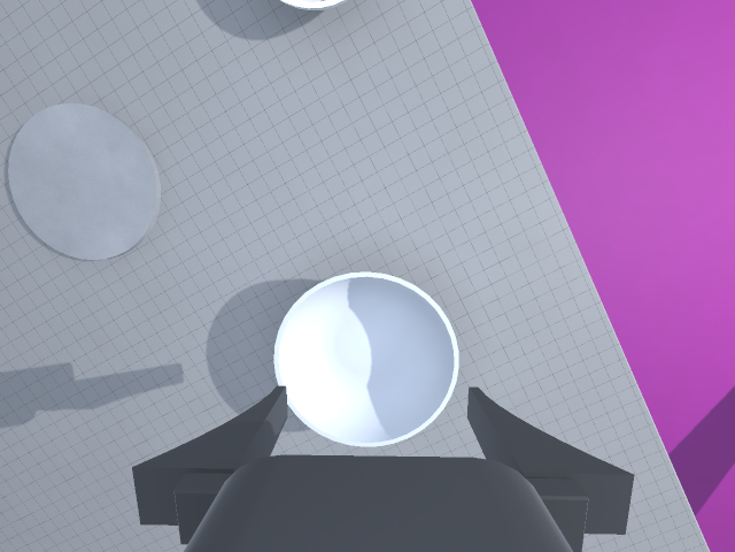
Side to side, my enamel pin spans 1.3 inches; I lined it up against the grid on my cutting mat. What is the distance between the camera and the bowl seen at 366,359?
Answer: 8.6 inches.
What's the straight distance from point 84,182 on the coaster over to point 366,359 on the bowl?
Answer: 9 inches.
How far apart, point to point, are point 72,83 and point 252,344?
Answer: 8.3 inches.
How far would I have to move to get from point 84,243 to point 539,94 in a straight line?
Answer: 42.6 inches.
